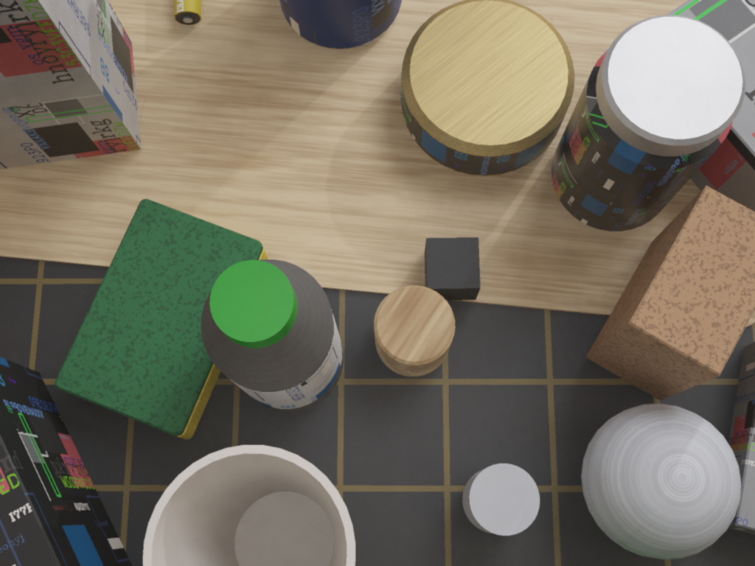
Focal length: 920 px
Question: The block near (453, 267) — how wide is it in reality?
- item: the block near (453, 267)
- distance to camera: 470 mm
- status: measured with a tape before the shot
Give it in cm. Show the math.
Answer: Depth ≈ 47.0 cm, as given
Edges: (425, 268), (479, 268)
Span in pixels = 479 - 425 = 54 px
Physical span = depth · span in pixels / focal length = 47.0 · 54 / 920 = 2.8 cm
